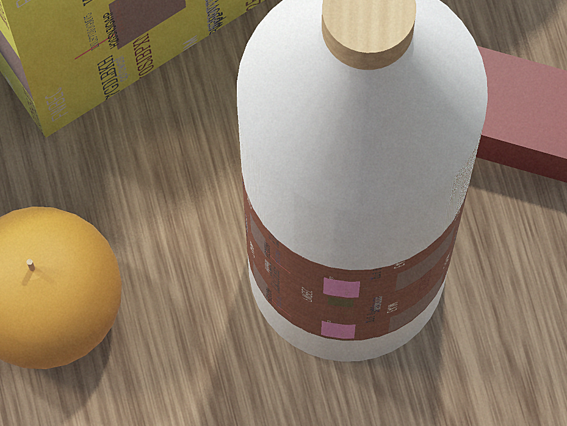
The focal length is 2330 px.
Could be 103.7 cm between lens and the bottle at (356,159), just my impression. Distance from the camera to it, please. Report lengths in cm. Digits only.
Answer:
78.5
